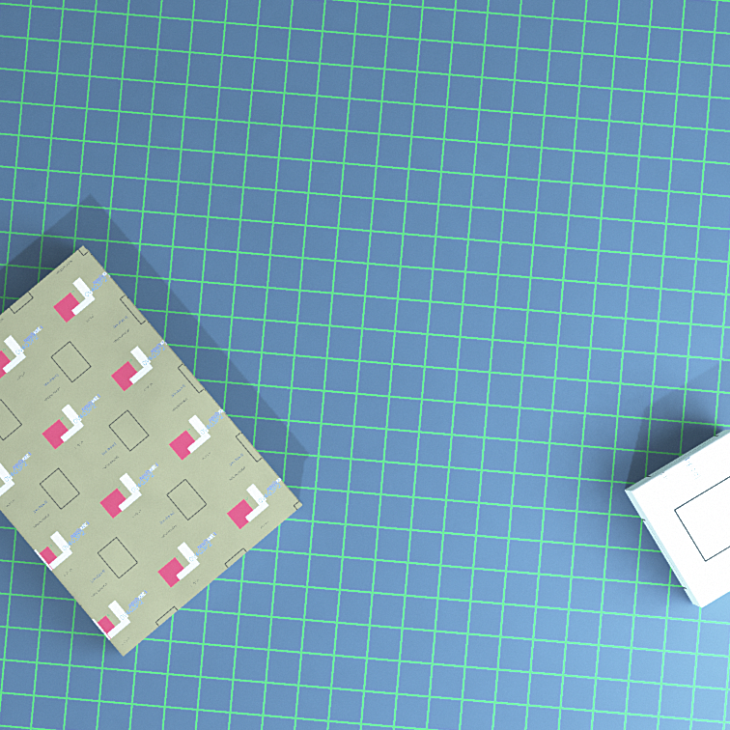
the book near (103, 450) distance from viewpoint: 6 feet
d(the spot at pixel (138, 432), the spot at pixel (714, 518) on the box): 1 foot
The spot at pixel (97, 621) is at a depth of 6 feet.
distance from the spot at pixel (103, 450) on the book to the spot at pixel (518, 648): 1 foot
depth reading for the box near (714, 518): 6 feet
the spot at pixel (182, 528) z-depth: 6 feet
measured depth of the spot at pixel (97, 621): 6 feet
